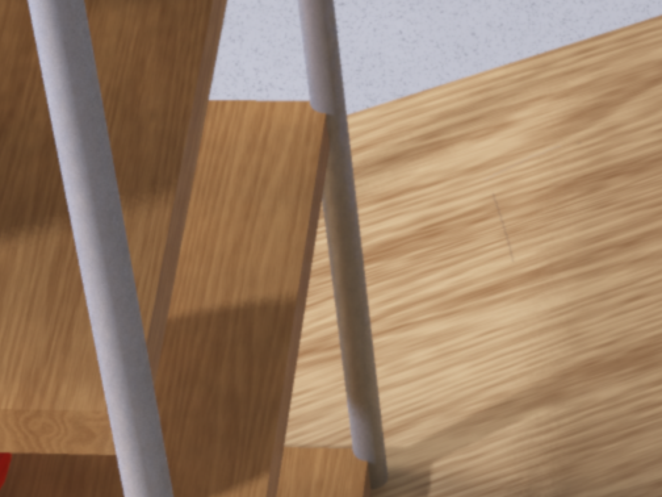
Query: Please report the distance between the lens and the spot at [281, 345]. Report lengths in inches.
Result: The camera is 49.3 inches from the spot at [281, 345].
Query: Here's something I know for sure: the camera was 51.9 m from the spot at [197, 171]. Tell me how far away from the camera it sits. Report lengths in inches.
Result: It looks closer to 51.9 inches, so I'd double-check that 51.9 m.
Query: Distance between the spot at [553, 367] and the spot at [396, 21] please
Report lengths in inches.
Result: They're about 48 inches apart.
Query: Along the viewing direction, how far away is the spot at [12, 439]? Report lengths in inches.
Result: I'd estimate 38.7 inches.
